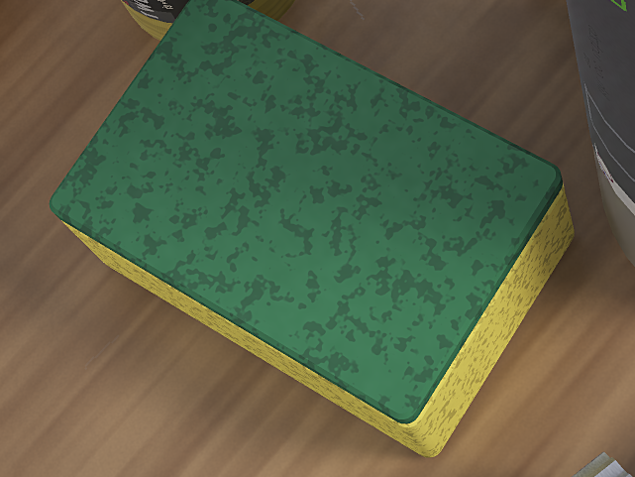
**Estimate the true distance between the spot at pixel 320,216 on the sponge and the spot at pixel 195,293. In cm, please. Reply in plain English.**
3.1 cm

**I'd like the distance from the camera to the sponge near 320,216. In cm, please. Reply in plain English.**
36.8 cm, roughly.

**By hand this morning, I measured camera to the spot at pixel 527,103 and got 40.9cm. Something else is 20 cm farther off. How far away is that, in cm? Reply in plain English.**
Going by the figure you gave, it's 60.9 cm.

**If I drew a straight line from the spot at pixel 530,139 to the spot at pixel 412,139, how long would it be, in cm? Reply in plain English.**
Straight line: 4.7 cm.

